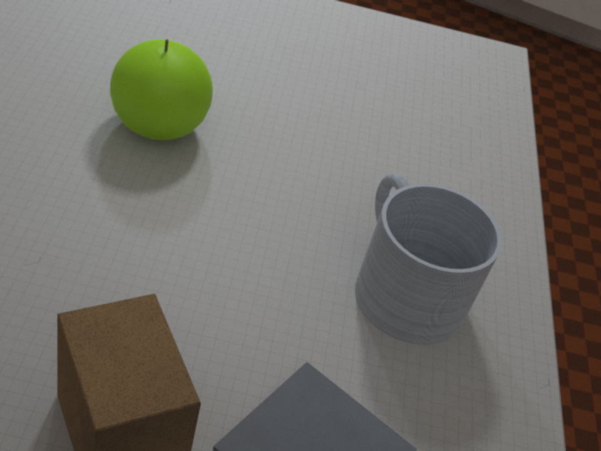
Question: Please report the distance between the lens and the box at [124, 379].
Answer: 45.9 cm

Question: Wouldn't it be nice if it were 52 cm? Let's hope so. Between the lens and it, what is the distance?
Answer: 45.9 cm

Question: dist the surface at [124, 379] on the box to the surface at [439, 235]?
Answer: 29.1 cm

